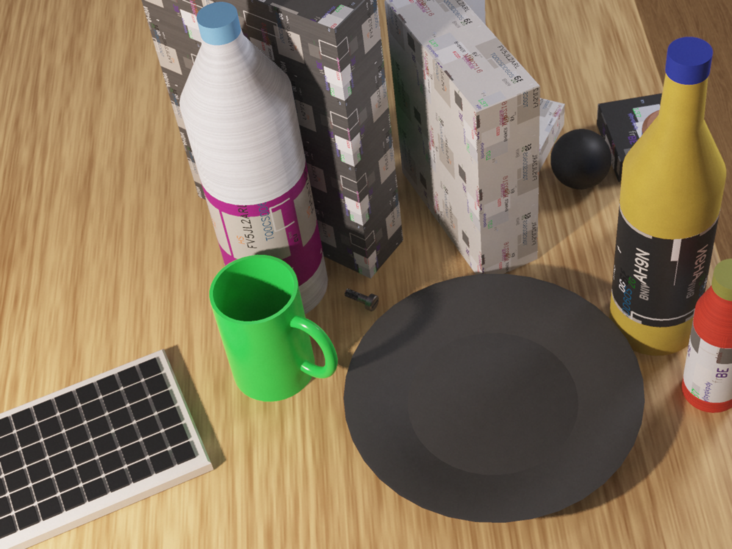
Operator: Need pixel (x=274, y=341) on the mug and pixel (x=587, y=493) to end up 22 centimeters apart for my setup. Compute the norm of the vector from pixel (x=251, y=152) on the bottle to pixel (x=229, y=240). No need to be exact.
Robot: 11 centimeters
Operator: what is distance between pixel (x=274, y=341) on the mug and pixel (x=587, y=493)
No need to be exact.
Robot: 27 centimeters
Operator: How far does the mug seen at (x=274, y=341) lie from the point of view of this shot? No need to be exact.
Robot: 100 centimeters
